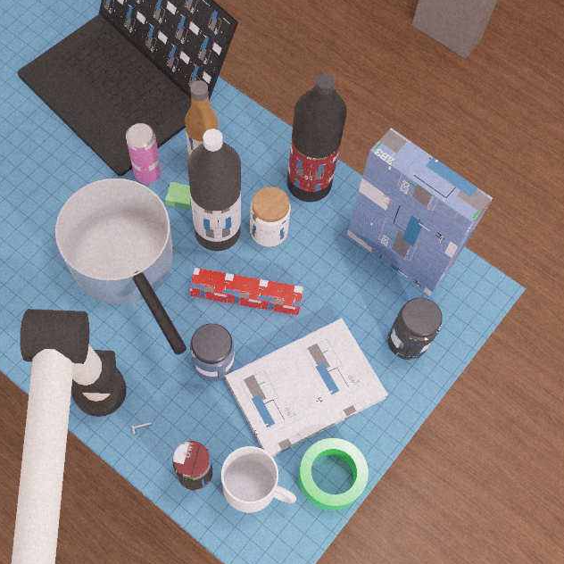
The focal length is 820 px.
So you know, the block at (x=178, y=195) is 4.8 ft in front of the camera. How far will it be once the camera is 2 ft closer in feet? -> 2.8 ft
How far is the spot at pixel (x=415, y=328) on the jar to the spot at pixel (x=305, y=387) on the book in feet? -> Around 0.7 ft
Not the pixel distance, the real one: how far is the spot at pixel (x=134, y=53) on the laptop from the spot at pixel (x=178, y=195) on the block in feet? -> Around 1.1 ft
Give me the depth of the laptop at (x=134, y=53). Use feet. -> Around 5.2 ft
